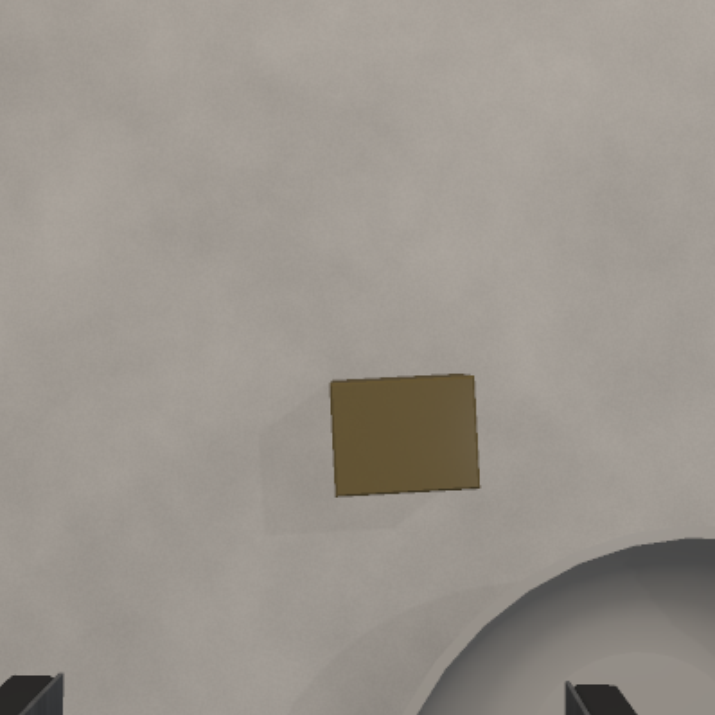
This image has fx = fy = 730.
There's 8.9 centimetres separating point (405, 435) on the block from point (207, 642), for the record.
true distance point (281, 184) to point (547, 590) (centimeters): 13.5
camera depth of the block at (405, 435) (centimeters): 18.9
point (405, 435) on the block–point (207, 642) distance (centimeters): 8.9
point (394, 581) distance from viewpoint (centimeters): 21.6
